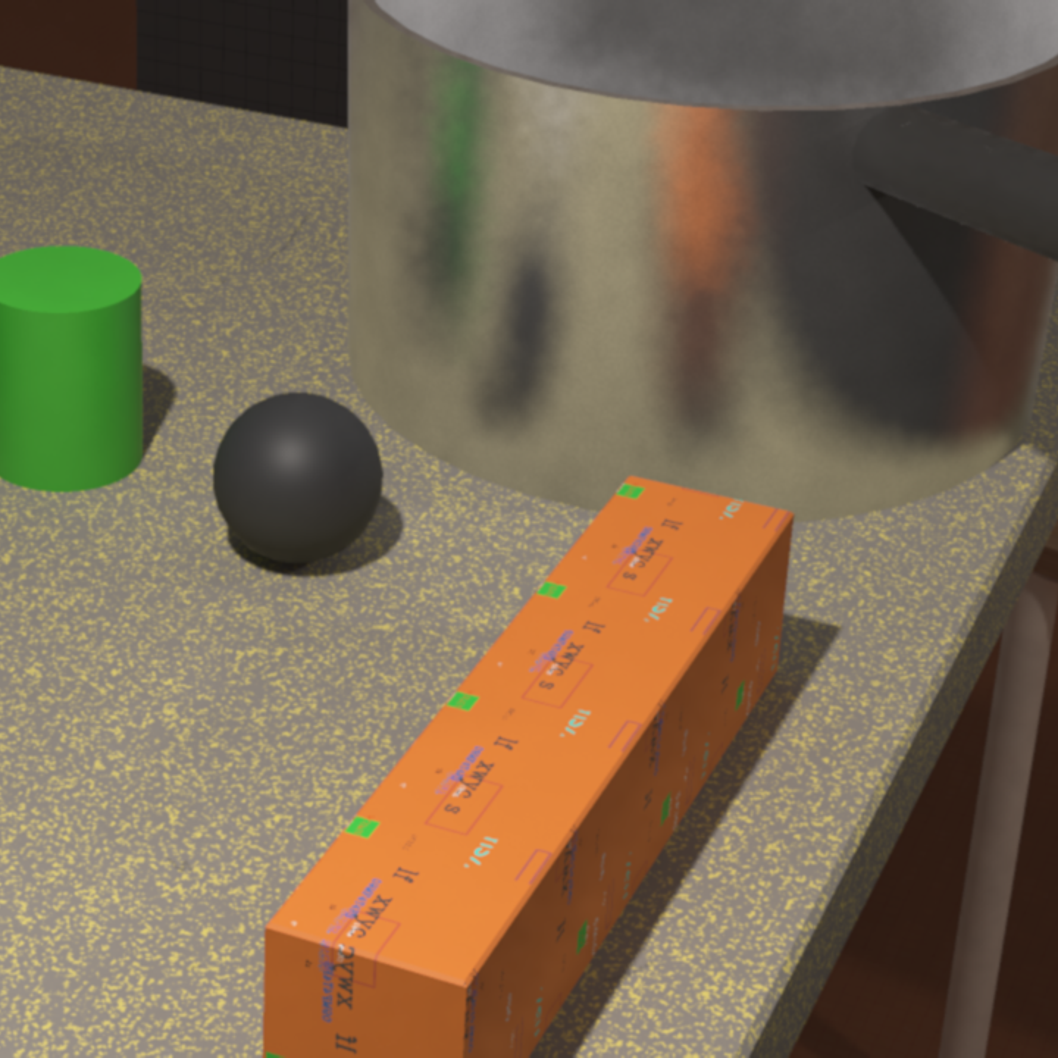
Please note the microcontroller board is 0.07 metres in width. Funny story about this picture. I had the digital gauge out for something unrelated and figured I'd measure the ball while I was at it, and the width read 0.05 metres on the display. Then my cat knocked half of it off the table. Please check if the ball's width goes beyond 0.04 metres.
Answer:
yes
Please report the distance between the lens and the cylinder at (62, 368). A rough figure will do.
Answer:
0.96 metres
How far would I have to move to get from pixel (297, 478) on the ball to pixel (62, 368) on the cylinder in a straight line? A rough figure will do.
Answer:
0.09 metres
